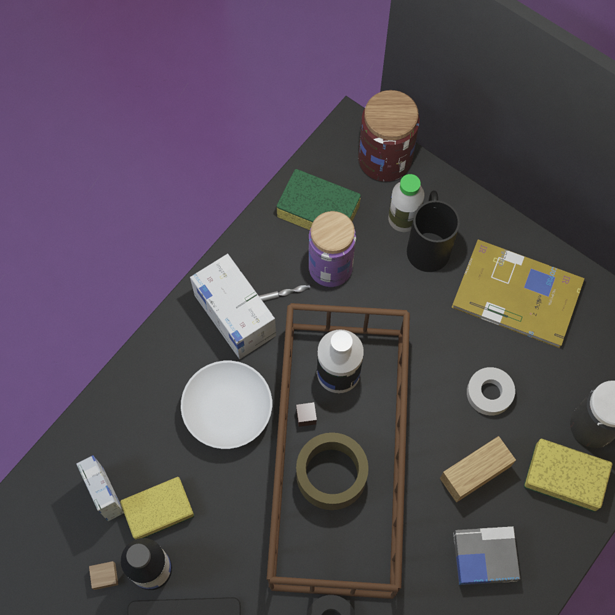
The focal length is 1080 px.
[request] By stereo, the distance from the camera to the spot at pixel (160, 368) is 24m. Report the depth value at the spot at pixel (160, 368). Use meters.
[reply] I think there's been a mix-up: it looks like 1.64m, not 24m.
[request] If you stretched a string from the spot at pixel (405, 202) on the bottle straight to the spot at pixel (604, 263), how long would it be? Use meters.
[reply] Approximately 0.51m
